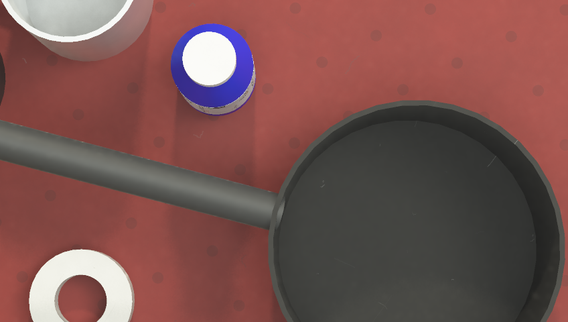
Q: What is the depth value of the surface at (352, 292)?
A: Estimated at 1241 millimetres.
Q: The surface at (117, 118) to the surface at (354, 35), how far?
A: Straight line: 156 millimetres.
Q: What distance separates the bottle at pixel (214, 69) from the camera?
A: Approximately 1132 millimetres.
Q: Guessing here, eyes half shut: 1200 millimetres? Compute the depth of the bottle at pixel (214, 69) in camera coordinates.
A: 1132 millimetres or so.
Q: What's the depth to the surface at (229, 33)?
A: Estimated at 1161 millimetres.
